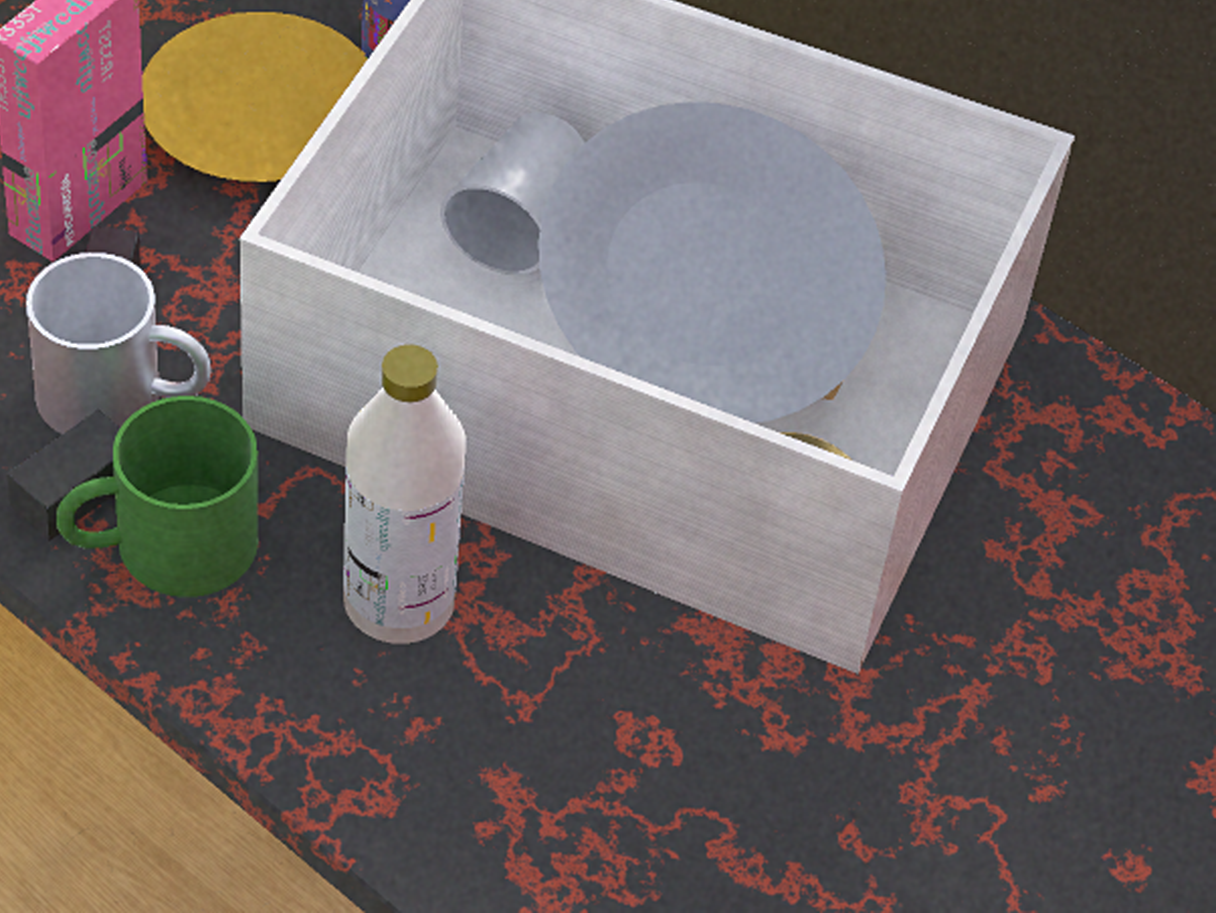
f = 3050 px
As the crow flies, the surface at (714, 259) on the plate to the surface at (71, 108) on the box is 1.3 ft.
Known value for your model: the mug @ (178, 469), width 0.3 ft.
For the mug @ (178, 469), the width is 0.3 ft.
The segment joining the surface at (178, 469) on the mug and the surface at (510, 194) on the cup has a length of 0.8 ft.
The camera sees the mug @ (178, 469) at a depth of 5.7 ft.
